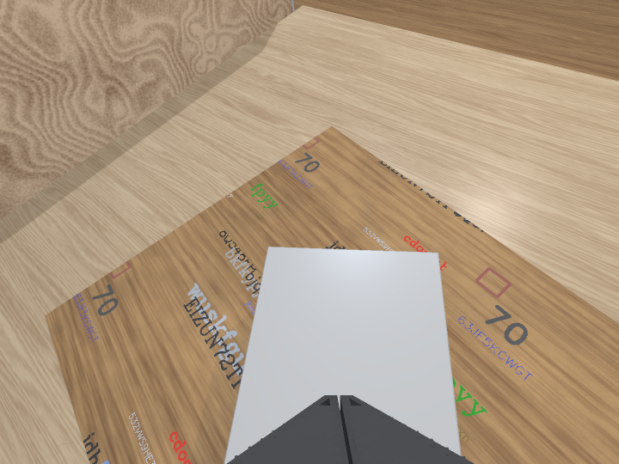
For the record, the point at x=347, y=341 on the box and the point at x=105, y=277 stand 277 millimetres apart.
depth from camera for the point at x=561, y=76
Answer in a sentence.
The depth is 426 millimetres.
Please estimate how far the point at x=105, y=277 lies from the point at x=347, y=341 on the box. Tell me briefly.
Straight line: 277 millimetres.
